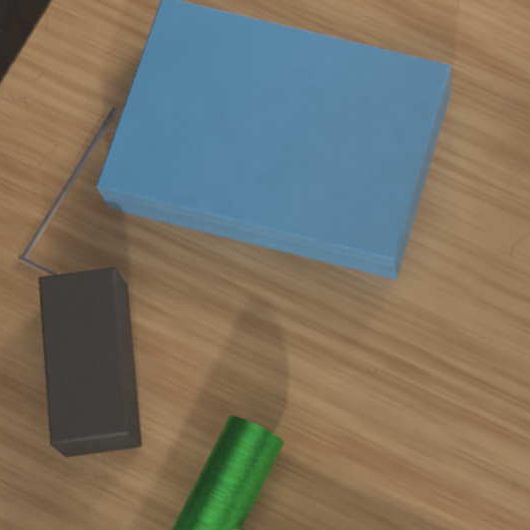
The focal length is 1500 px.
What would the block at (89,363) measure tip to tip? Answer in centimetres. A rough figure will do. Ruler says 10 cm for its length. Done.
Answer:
10 cm.
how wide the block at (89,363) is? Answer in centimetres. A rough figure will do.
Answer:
5 cm
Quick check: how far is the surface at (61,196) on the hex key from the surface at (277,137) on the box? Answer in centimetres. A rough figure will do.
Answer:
It comes to 13 cm.
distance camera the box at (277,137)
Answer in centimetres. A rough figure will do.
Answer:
Depth: 85 cm.
